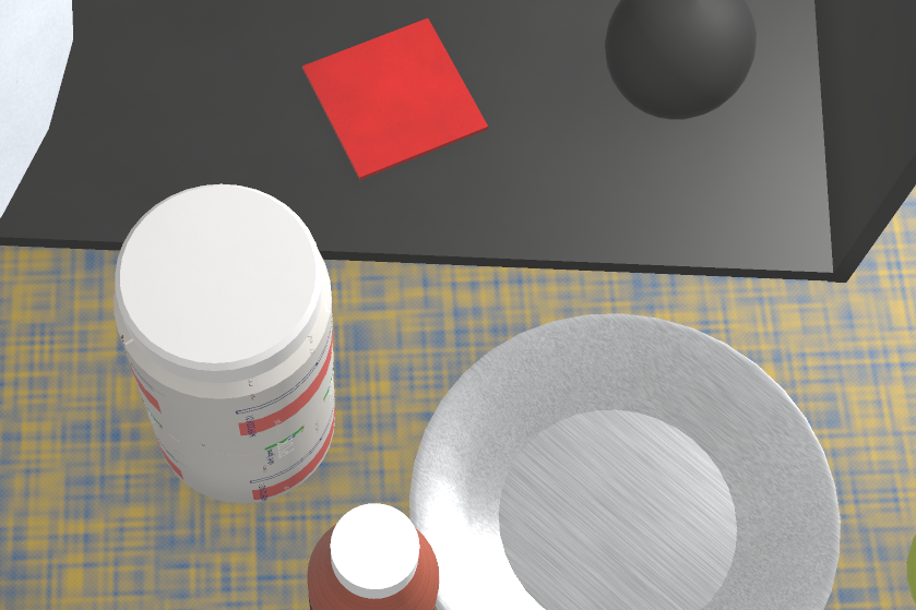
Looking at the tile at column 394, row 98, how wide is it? 6.5 centimeters
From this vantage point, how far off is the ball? 64.5 centimeters
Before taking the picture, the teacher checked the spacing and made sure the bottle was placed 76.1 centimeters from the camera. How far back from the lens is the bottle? 76.1 centimeters
